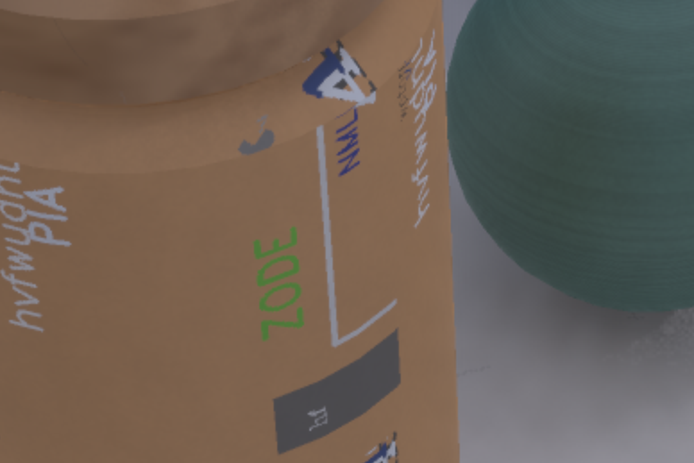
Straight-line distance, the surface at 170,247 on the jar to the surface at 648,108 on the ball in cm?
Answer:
~10.8 centimeters.
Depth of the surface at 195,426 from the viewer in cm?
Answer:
~37.8 centimeters.
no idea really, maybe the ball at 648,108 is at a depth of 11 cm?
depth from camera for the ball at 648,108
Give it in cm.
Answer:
~45 centimeters.
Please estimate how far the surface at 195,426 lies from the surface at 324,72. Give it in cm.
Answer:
~4.5 centimeters.
